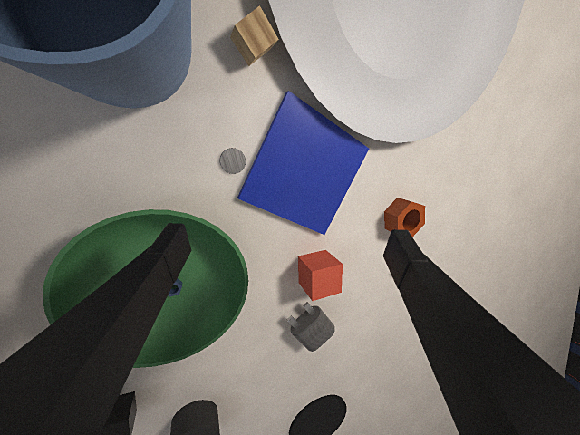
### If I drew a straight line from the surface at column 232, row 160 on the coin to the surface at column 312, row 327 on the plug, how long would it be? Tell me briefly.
About 18.6 centimetres apart.

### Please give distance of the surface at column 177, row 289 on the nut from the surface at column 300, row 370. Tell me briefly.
About 19.3 centimetres apart.

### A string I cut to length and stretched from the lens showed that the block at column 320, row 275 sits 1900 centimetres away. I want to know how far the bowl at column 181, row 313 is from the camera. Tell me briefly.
About 20.7 centimetres from the camera.

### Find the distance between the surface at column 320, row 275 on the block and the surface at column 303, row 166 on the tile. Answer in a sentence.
My estimate is 10 centimetres.

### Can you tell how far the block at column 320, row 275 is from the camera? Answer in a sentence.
About 21.9 centimetres, going by the photo. Is 1900 centimetres a typo?

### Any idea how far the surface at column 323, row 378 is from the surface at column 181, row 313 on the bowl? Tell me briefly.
Around 22 centimetres, point to point.

